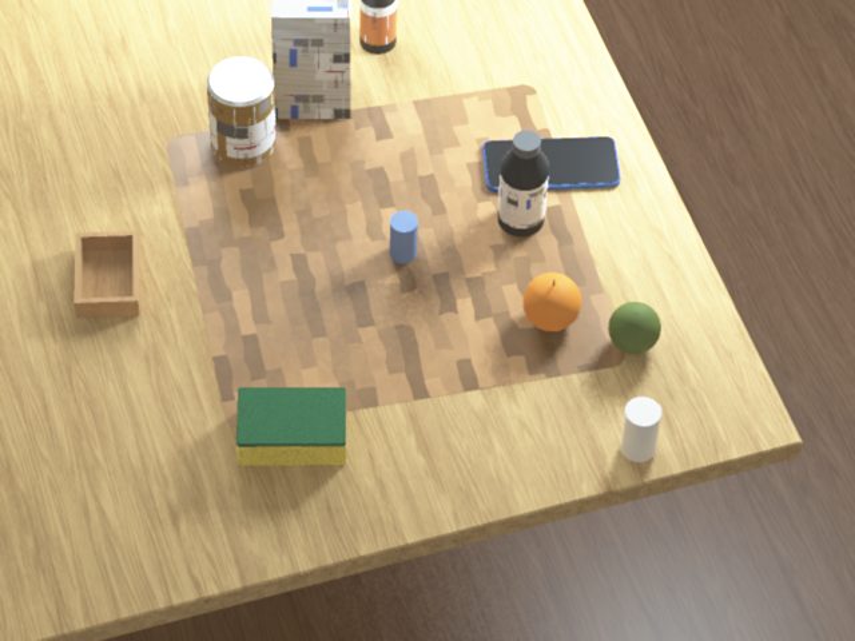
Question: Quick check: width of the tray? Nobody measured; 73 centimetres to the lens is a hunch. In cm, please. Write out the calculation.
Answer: Depth: about 295.8 cm
Edges: (75, 274), (139, 274)
Size in pixels = 139 - 75 = 64 px
Focal length: about 2730 px
True size = depth * size in pixels / focal length = 295.8 * 64 / 2730 = 6.9 cm
